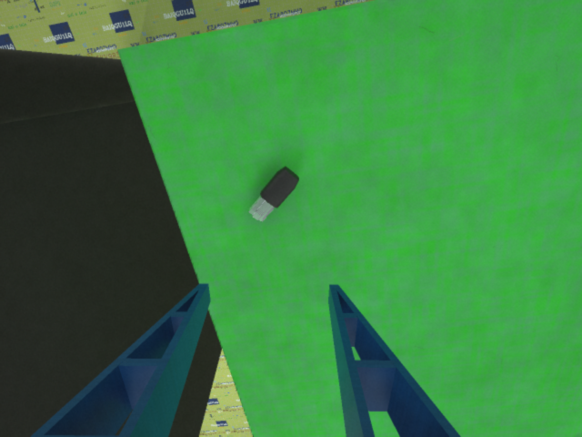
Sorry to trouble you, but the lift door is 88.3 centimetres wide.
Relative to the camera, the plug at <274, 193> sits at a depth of 19.8 centimetres.
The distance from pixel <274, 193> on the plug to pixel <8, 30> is 102 centimetres.
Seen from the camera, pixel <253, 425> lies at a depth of 32.1 centimetres.
